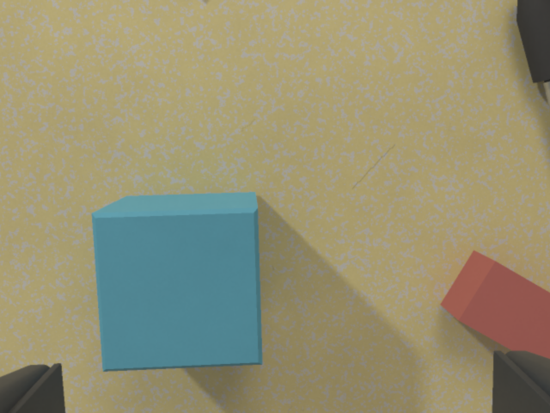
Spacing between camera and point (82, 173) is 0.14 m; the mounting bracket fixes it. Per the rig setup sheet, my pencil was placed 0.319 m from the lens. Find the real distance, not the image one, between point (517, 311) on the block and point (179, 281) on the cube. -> 0.086 m
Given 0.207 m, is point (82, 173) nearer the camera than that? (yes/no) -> Yes
